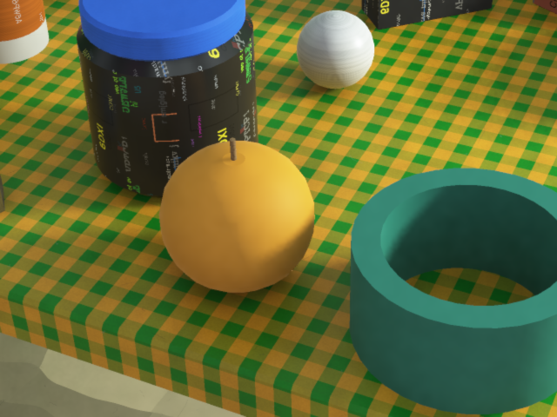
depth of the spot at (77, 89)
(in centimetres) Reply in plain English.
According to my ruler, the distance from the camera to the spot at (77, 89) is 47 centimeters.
Seen from the camera, the spot at (77, 89) lies at a depth of 47 centimeters.
